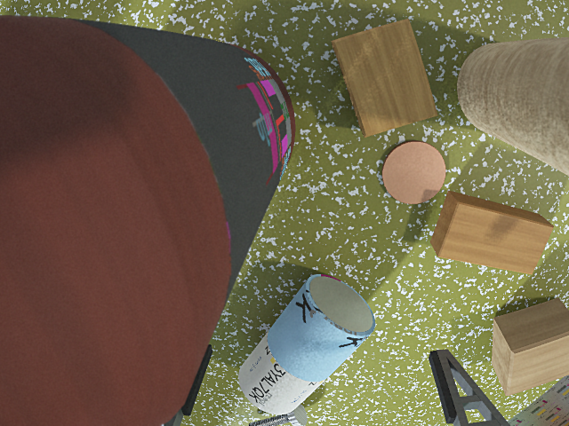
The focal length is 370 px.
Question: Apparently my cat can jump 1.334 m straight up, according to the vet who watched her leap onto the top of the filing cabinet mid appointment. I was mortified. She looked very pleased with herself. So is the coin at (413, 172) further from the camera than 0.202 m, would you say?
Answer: no

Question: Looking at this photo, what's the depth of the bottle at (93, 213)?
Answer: 0.027 m

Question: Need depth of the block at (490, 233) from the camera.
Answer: 0.122 m

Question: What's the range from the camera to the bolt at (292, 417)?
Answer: 0.177 m

